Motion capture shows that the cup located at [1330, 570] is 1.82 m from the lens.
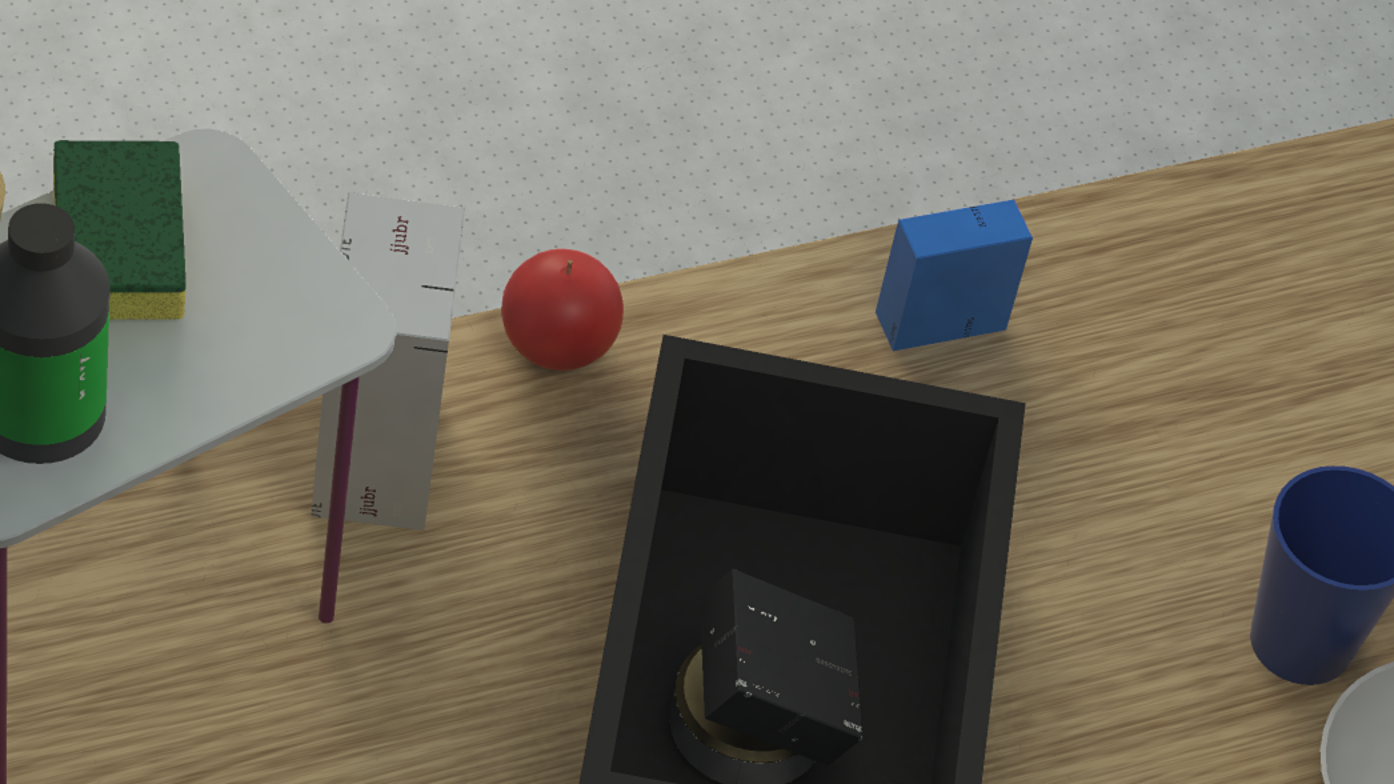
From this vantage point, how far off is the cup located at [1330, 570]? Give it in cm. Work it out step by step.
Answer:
Depth ≈ 182.0 cm (from the question)
No estimate is needed, so the answer is 182.0 cm.
